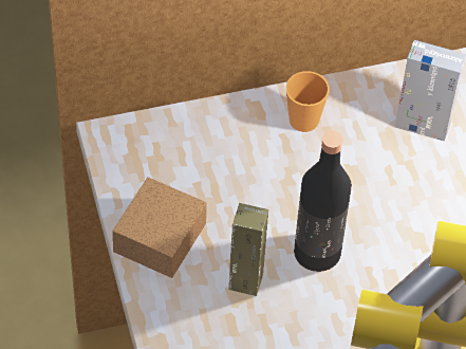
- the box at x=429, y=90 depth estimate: 288 cm
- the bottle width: 7 cm
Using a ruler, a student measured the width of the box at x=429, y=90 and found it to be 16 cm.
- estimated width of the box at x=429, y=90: 16 cm
